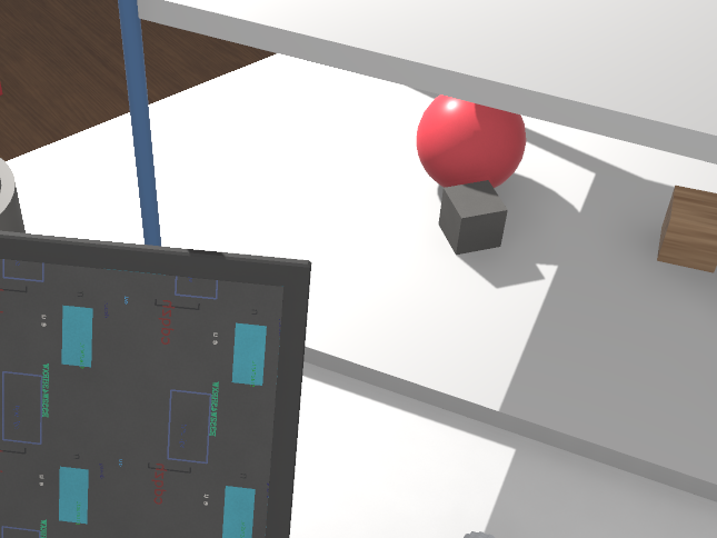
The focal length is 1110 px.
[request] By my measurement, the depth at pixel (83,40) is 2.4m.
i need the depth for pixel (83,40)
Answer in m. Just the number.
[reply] 2.4
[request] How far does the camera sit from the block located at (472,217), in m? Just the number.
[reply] 0.626
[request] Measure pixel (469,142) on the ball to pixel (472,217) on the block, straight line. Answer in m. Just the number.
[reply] 0.044
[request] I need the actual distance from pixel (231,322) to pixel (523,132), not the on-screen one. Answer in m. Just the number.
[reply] 0.309
